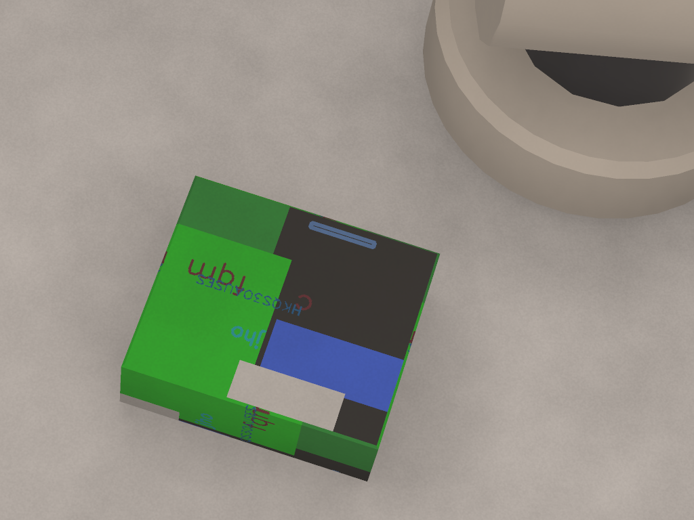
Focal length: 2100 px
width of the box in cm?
7.9
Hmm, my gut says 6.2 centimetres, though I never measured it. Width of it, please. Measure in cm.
7.9
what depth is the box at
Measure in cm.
63
